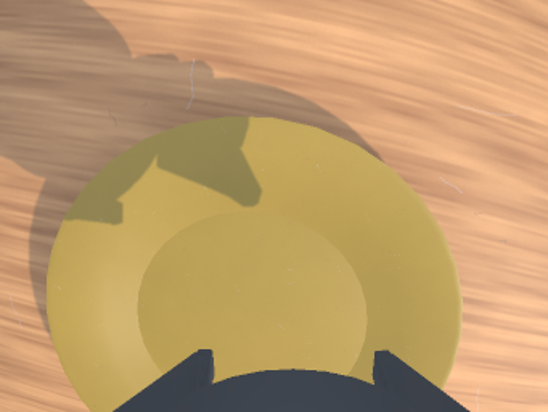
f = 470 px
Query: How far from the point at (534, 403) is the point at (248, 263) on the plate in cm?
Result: Around 19.5cm.
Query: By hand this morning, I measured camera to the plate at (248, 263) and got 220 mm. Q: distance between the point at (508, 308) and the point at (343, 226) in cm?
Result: Around 10.4cm.
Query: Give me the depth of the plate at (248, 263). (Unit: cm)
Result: 22cm.
